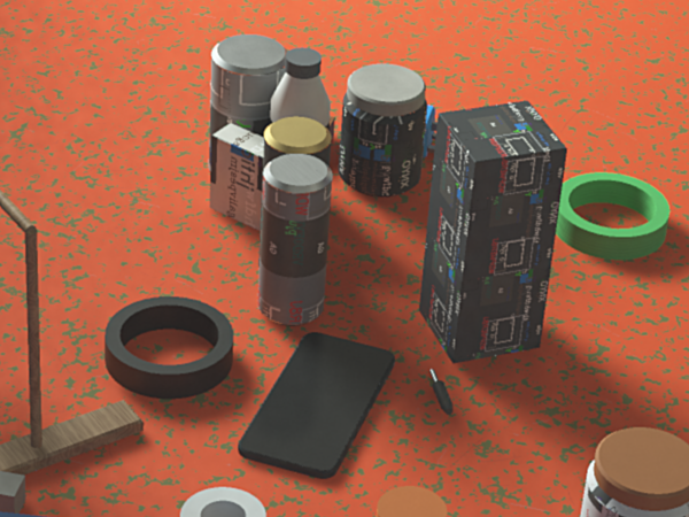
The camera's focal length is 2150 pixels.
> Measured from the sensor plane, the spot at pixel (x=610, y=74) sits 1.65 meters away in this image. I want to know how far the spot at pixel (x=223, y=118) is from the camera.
roughly 1.46 meters
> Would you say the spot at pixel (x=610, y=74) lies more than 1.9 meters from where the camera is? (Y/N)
N
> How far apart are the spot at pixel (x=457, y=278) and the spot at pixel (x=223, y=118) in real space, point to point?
roughly 0.24 meters
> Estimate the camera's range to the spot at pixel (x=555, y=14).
roughly 1.72 meters
